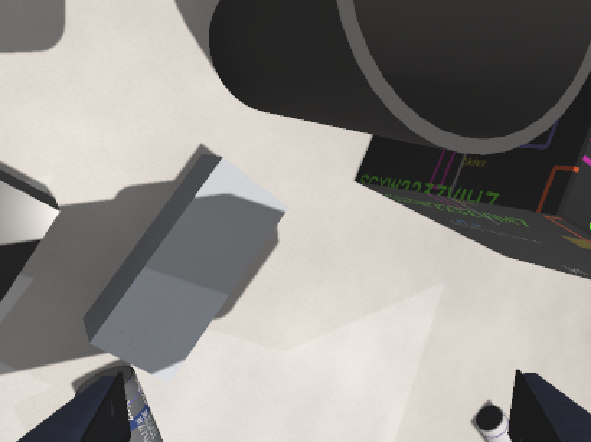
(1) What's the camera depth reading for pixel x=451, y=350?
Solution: It's 25 centimeters away.
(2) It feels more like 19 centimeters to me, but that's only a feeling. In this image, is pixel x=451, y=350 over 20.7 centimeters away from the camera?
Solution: Yes
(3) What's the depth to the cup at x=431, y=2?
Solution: Close to 15.3 centimeters.
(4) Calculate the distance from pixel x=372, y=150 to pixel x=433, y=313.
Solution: Just about 8 centimeters.
